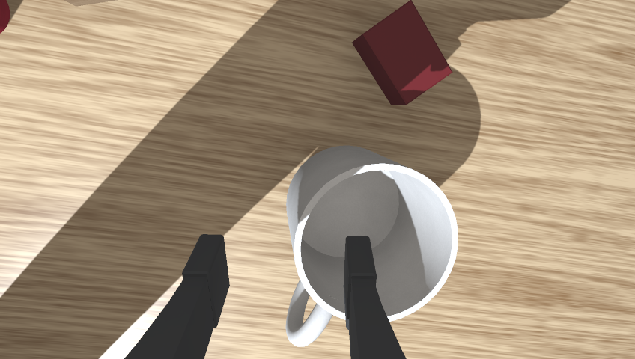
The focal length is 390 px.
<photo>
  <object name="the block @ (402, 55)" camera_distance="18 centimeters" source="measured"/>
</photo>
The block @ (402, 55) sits 18 centimeters from the camera.
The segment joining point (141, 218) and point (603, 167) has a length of 26 centimeters.
